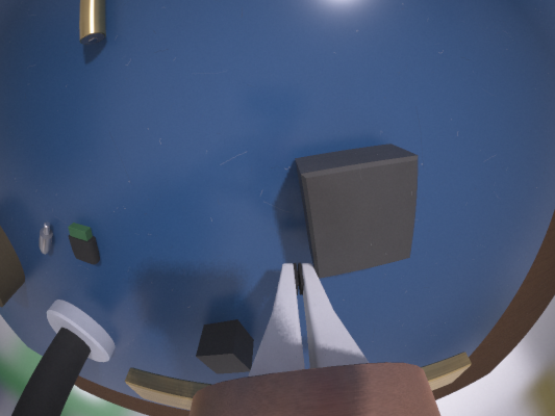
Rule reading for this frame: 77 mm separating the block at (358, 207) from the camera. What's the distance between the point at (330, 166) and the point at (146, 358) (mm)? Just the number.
239
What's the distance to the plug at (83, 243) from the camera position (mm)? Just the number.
103
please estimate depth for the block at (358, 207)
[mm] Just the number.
77
